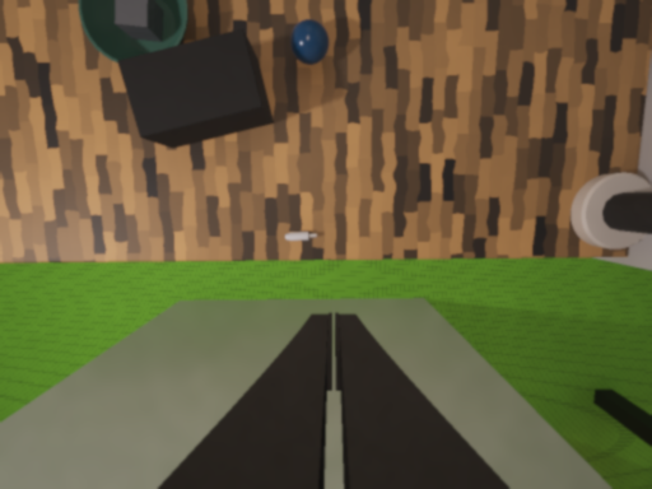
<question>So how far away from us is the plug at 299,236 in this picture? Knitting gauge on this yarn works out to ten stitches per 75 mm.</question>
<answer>Approximately 402 mm.</answer>
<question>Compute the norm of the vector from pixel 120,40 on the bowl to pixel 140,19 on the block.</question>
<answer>Approximately 50 mm.</answer>
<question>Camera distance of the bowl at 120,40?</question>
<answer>Approximately 375 mm.</answer>
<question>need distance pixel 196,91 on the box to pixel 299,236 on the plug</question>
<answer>Approximately 186 mm.</answer>
